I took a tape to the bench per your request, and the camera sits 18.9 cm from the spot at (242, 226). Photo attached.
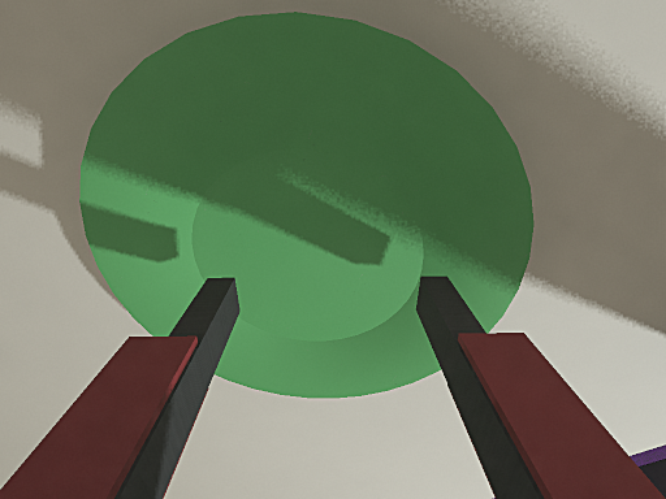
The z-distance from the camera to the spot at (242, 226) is 18.9 cm.
